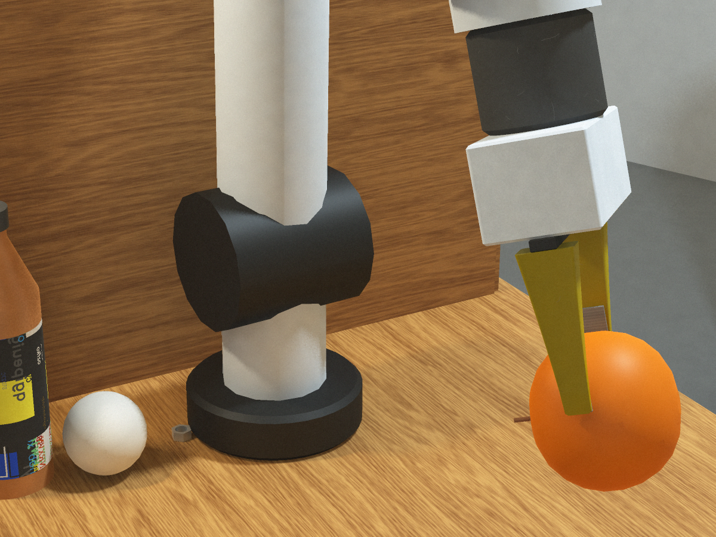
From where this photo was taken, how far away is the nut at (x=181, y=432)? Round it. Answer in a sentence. The depth is 107 centimetres.
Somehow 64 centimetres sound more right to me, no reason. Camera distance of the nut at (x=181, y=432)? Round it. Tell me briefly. Roughly 107 centimetres.
